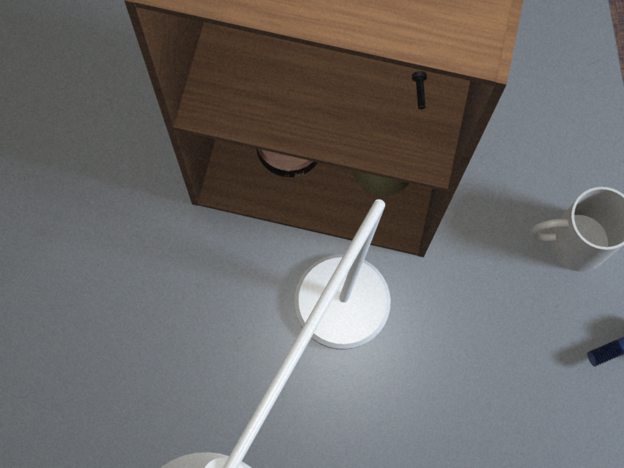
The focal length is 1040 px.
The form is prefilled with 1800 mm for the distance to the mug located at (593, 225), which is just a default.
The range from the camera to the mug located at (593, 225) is 1313 mm.
